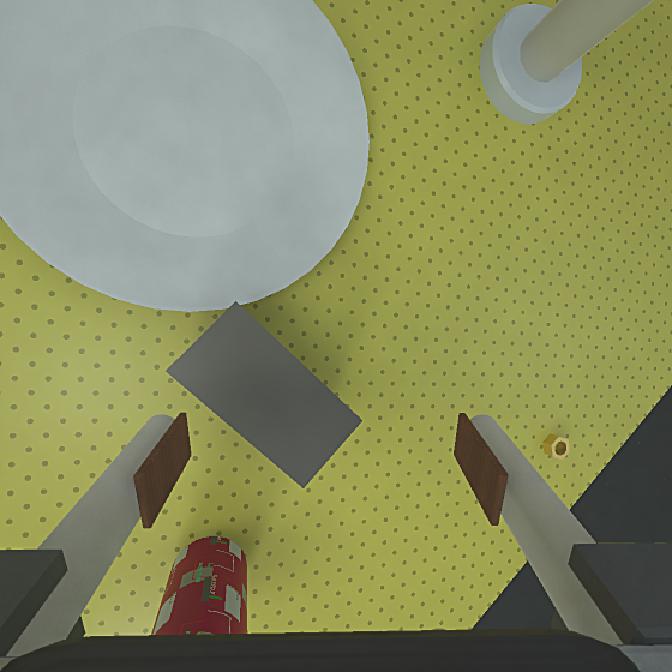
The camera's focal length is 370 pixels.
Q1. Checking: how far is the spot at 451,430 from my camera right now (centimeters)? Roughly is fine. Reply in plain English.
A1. It's about 32 cm away.

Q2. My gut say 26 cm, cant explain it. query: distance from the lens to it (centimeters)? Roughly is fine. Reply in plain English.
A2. Roughly 32 cm.

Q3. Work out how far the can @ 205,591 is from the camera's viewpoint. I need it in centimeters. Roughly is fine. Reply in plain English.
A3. 21 cm, roughly.

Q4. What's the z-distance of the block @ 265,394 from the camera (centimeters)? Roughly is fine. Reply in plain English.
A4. Estimated at 20 cm.

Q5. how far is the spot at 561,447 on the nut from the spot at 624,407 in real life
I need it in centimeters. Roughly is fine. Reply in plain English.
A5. Looks like 9 cm.

